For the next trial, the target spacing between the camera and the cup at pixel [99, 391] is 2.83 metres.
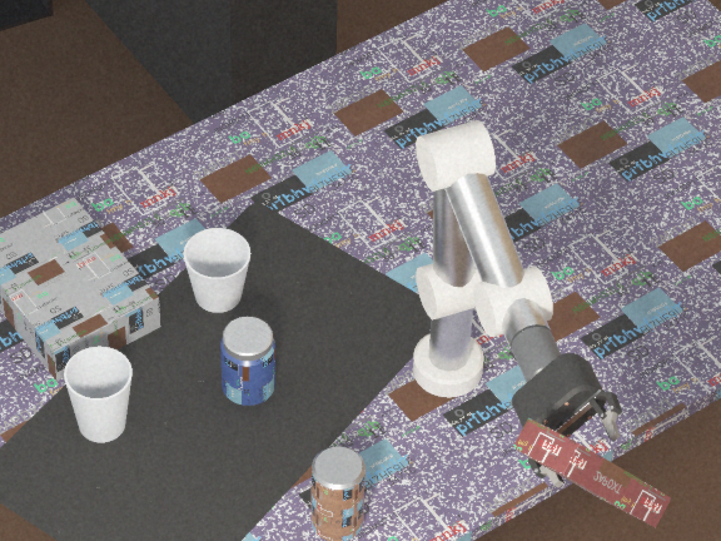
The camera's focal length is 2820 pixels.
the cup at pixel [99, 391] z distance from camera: 3.65 metres
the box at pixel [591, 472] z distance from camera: 3.18 metres
